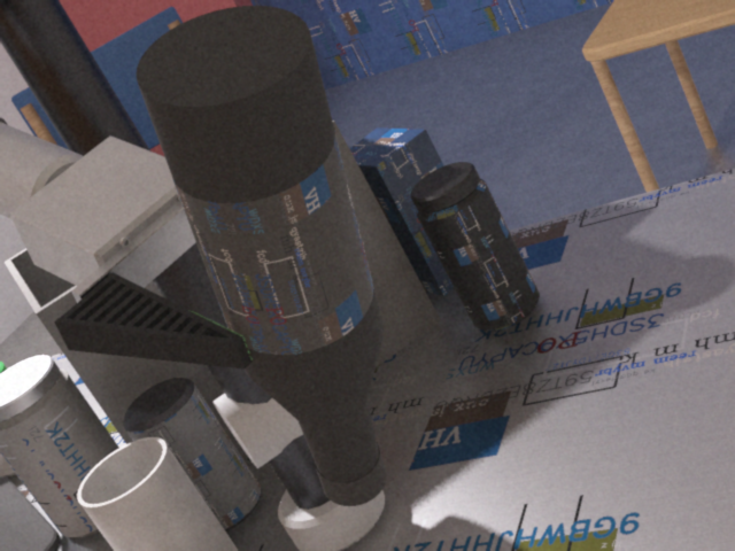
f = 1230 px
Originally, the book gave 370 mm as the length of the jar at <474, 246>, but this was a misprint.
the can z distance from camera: 985 mm
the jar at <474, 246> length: 151 mm
